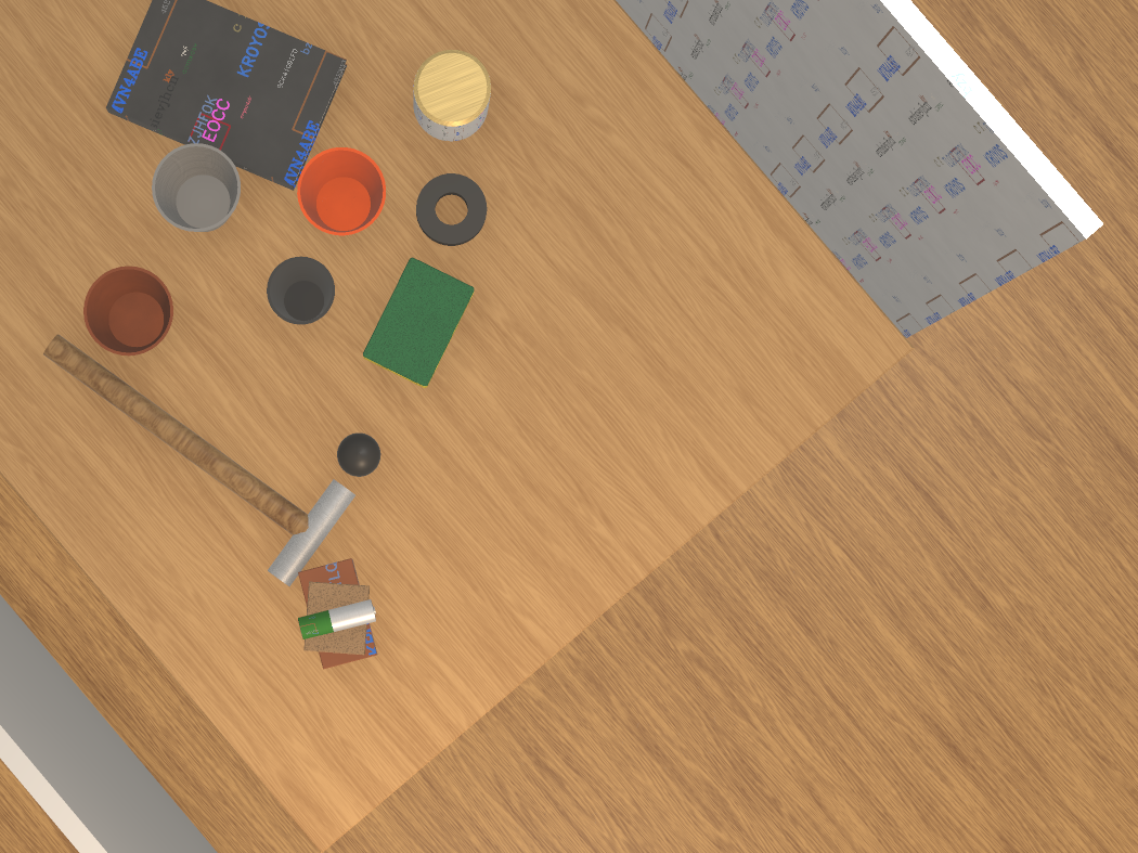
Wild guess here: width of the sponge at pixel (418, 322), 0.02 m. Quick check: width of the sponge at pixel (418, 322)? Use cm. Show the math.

Depth ~ 332.6 cm
Edges: (386, 306), (450, 338)
Apparent span = sqrt((450 - 386)**2 + (338 - 306)**2) = 72 px
Focal length ~ 3420 px
Real span = depth * apparent span / focal length = 332.6 * 72 / 3420 = 7.0 cm
